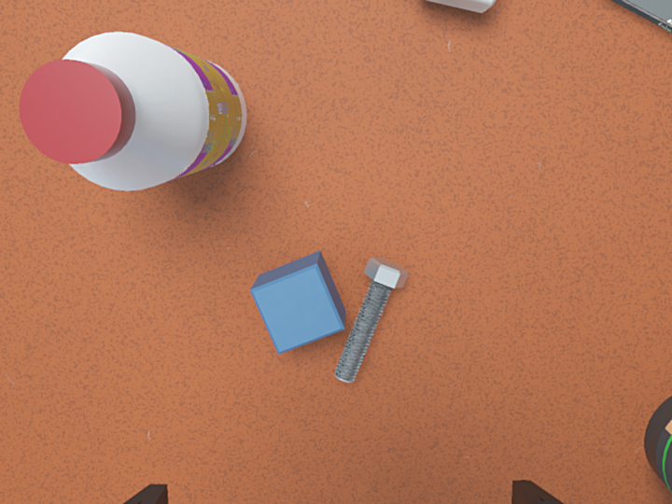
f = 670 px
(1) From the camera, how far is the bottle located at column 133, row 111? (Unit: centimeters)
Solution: It's about 20.4cm away.
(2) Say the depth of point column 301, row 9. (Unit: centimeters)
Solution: It's roughly 32.8cm from the lens.
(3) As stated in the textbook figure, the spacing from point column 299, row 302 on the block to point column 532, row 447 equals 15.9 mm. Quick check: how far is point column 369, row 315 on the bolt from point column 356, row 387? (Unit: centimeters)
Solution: It's about 4.8cm.
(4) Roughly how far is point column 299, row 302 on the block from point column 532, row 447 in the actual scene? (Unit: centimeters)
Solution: About 15.9cm, going by the photo. Is 15.9 mm a typo?
